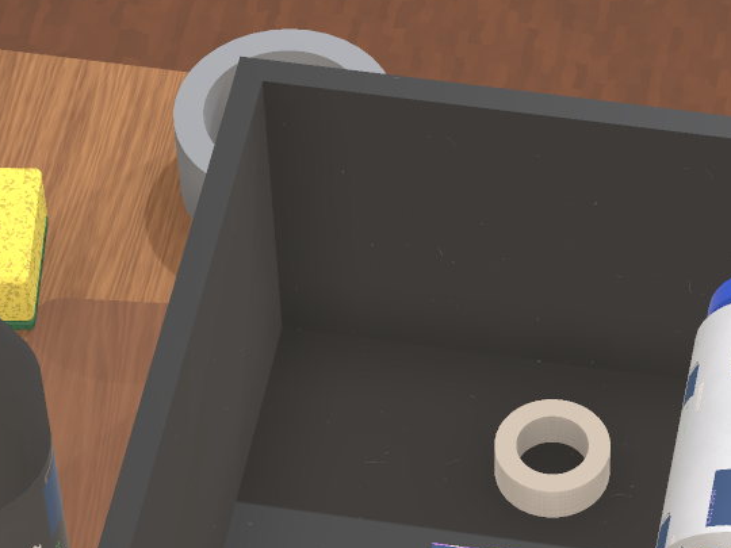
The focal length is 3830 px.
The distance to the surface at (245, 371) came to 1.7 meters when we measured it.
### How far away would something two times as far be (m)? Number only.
3.4

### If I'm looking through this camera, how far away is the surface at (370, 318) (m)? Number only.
1.76

